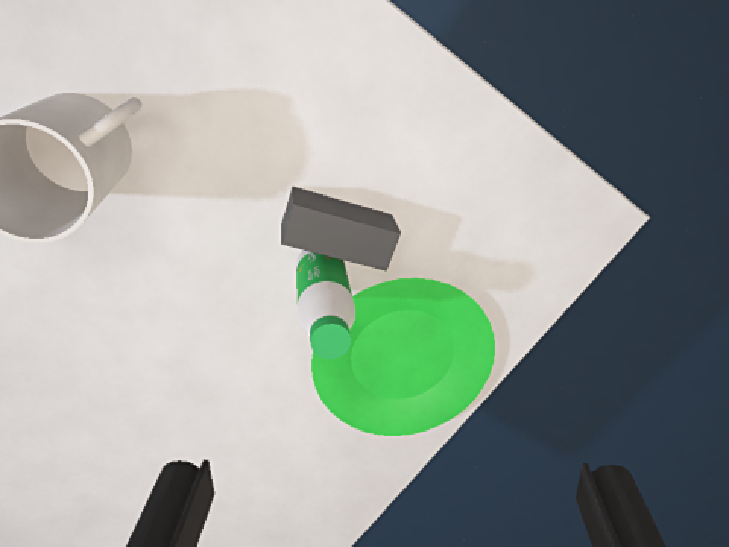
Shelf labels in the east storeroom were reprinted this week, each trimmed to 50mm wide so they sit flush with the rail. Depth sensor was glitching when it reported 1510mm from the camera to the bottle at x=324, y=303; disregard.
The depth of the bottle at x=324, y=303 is 454mm.
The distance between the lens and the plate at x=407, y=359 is 610mm.
